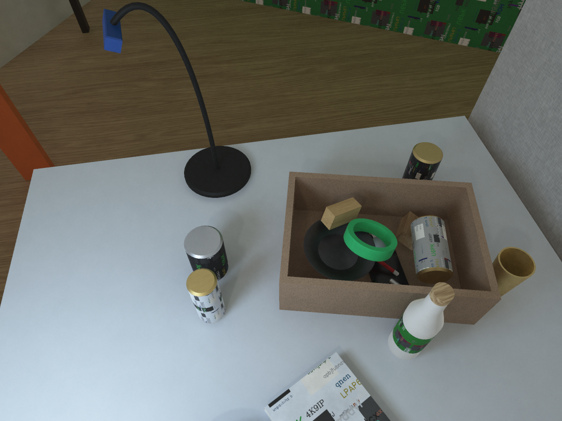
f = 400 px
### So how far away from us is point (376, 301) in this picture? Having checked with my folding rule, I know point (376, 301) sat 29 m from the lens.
It looks closer to 29.1 in, so I'd double-check that 29 m.

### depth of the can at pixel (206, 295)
about 26.9 in

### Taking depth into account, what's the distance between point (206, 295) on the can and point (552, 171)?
about 31 in

